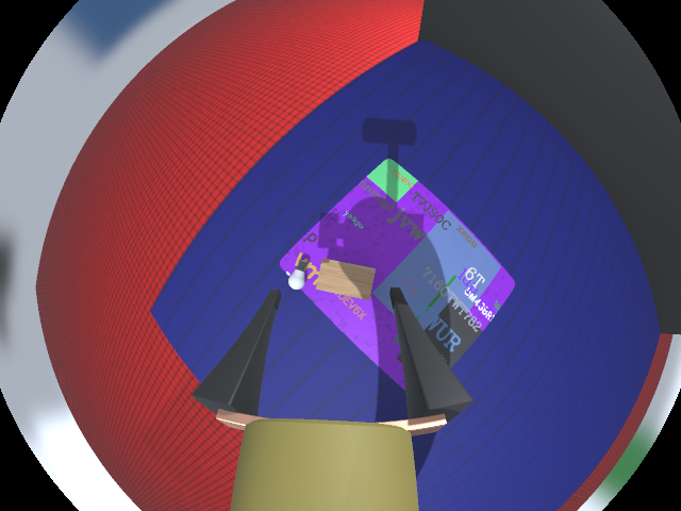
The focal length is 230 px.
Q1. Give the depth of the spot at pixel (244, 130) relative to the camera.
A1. 1135 mm

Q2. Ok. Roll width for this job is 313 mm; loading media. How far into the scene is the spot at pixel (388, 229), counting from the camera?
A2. 311 mm

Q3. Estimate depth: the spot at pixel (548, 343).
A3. 256 mm

